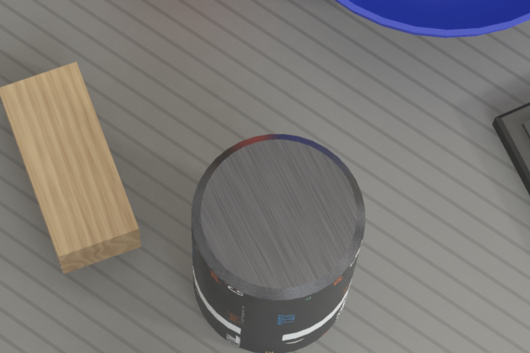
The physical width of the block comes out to 0.039 m.
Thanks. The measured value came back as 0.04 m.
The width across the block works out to 0.04 m.
